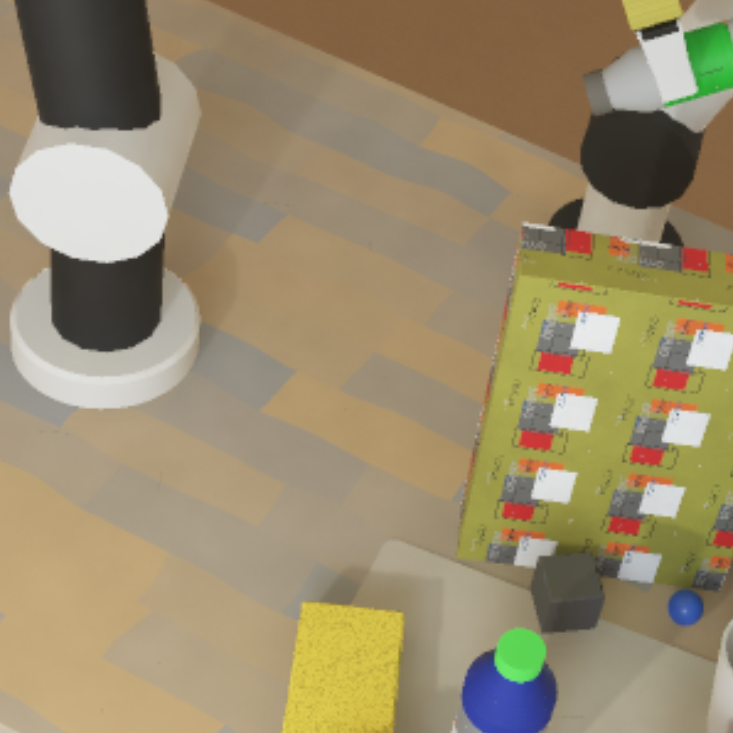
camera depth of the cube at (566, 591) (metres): 1.257
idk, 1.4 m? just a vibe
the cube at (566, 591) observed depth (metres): 1.257
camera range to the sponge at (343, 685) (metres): 1.18
